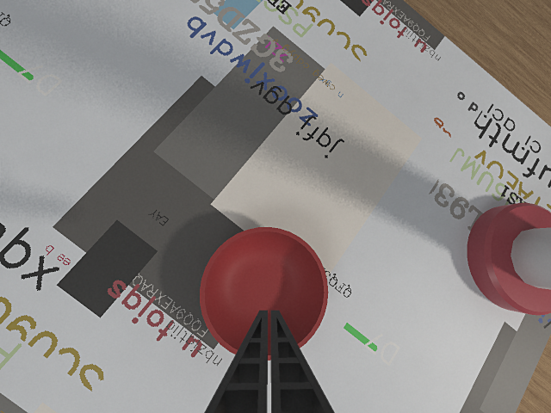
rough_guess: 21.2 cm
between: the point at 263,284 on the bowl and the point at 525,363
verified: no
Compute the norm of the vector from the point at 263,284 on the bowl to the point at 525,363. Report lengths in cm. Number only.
22.9

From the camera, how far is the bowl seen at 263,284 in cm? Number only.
21.2

